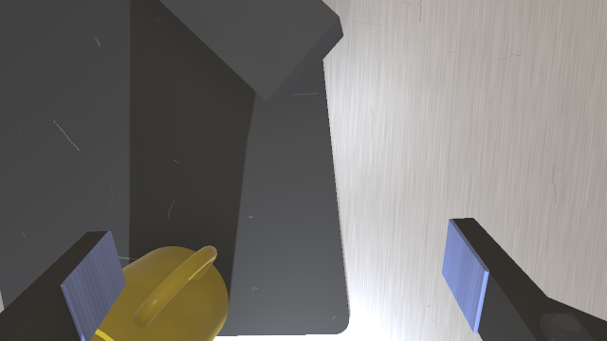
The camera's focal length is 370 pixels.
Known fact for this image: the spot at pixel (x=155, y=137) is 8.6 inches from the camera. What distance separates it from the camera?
8.6 inches

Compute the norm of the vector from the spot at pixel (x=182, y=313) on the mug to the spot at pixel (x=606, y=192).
approx. 8.5 inches

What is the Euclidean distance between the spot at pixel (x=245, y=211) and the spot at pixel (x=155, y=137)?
approx. 2.7 inches

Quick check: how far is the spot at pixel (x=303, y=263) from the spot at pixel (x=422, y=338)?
approx. 3.1 inches

